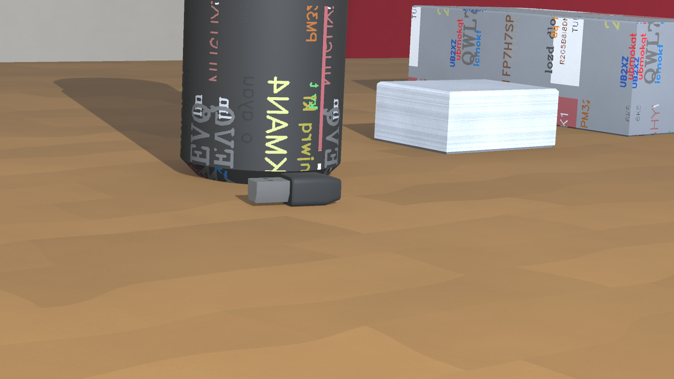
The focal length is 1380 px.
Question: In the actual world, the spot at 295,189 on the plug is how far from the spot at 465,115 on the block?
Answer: 17.1 cm.

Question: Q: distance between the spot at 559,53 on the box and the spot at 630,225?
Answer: 29.5 cm.

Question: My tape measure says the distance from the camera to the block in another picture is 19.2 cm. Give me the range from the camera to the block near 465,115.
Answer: 61 cm.

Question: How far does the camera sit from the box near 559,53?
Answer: 73.5 cm.

